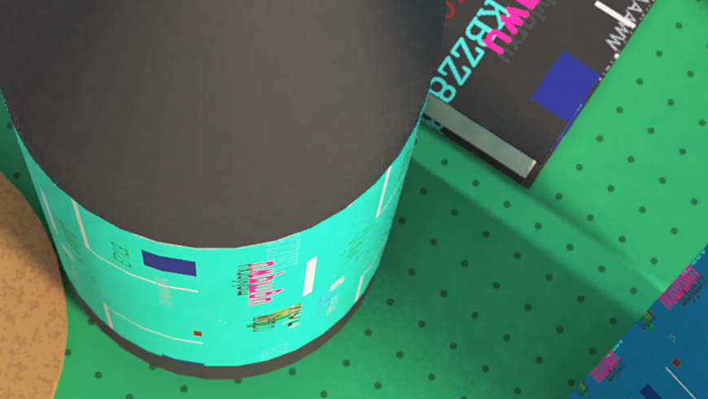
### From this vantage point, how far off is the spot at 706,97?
421 millimetres

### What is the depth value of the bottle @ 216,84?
262 millimetres

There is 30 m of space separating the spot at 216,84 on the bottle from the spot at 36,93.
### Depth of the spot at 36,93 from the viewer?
276 millimetres

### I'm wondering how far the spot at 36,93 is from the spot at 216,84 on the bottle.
It looks closer to 30 millimetres, so I'd double-check that 30 m.

